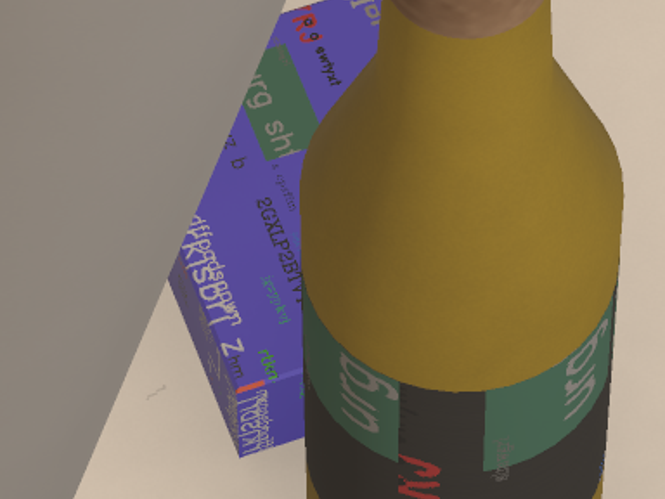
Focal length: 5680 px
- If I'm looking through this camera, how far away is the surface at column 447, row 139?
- 1004 millimetres
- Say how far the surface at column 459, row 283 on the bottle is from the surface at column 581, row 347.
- 42 millimetres
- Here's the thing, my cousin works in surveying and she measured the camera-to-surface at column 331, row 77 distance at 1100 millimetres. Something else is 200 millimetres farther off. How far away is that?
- 1300 millimetres
